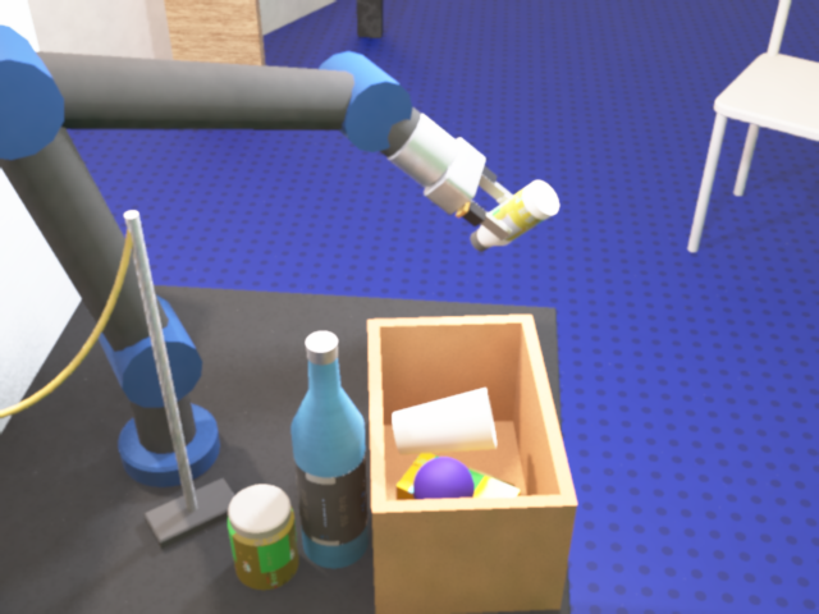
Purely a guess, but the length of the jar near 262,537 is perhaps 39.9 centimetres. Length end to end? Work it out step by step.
Depth ≈ 104.0 cm
Endpoints: (256, 485), (269, 589)
Apparent size = √((269 - 256)² + (589 - 485)²) = 105 px
Focal length ≈ 960 px
Physical size = depth × apparent size / focal length = 104.0 × 105 / 960 = 11.4 cm
